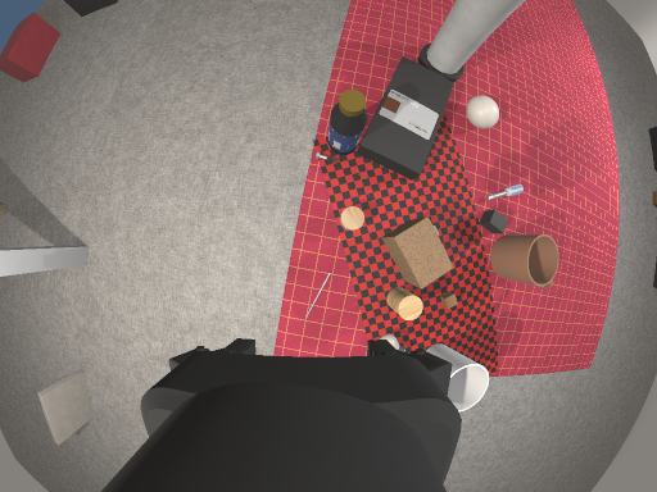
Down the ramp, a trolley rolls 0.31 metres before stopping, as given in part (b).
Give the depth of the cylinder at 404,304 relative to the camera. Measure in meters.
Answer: 0.35 metres
